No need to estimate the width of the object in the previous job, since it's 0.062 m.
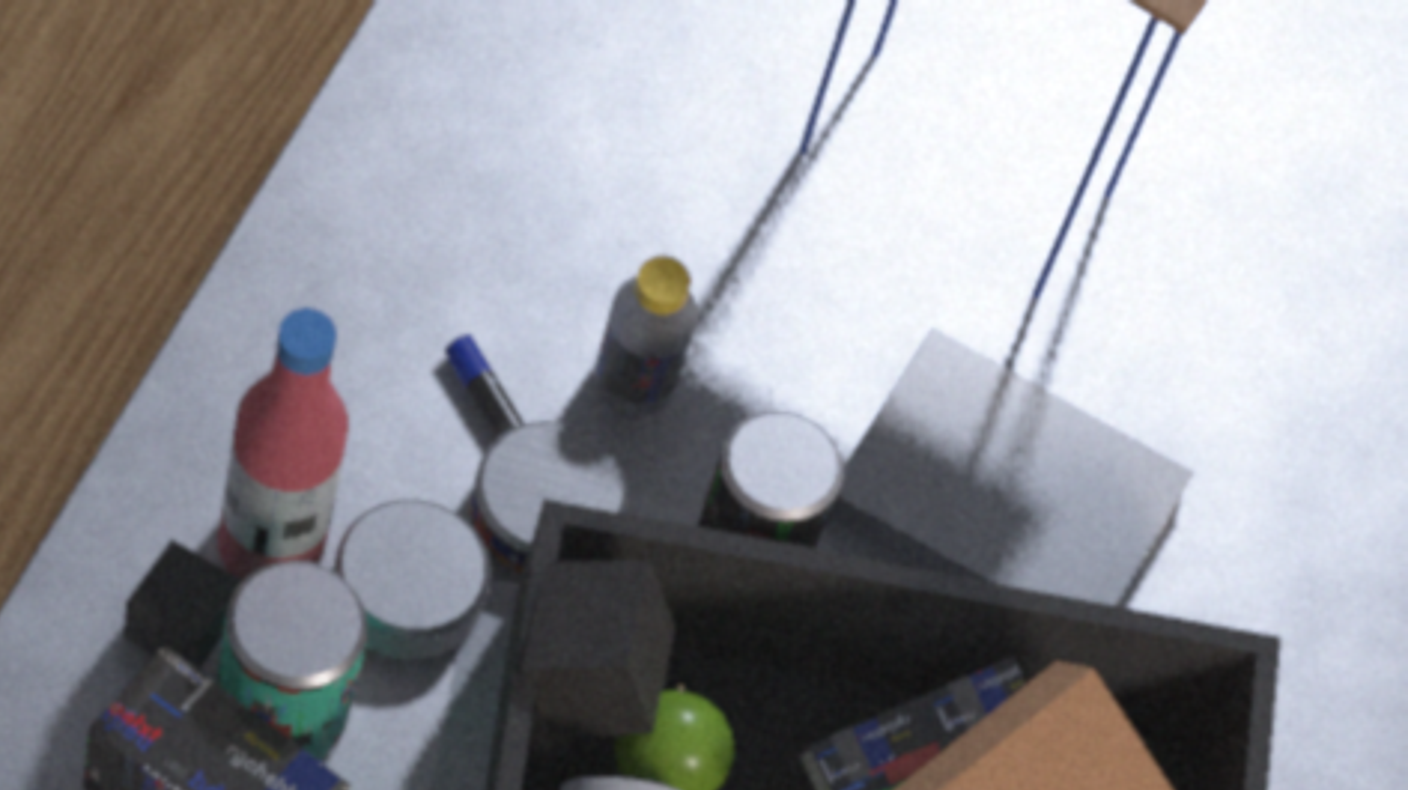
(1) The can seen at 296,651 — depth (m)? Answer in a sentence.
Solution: The range from the camera to the can seen at 296,651 is 2.62 m.
